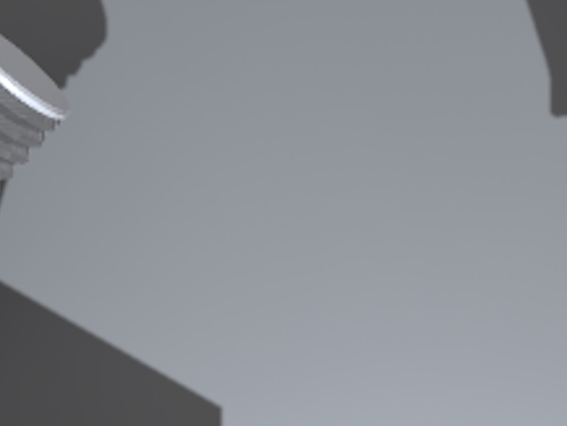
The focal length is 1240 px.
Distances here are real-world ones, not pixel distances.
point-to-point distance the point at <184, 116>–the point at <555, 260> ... 8 cm
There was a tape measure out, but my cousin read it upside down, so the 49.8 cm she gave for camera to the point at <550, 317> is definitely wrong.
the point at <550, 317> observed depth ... 24.6 cm
